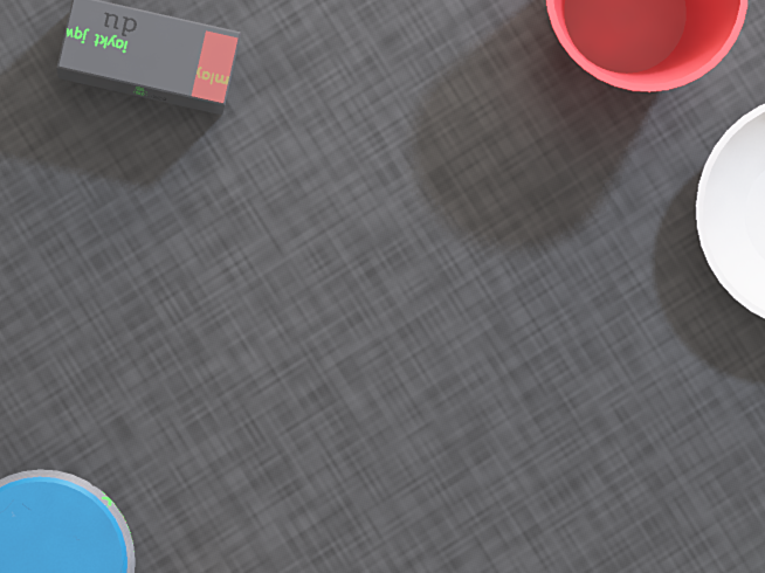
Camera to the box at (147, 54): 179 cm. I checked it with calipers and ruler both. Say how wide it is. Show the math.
Depth = 179.0 cm, as given
Edges: (138, 95), (157, 13)
Span in pixels = √((157 − 138)² + (95 − 13)²) = 84 px
Focal length ≈ 4560 px
Actual span = depth × span in pixels ÷ focal length = 179.0 × 84 ÷ 4560 = 3.3 cm
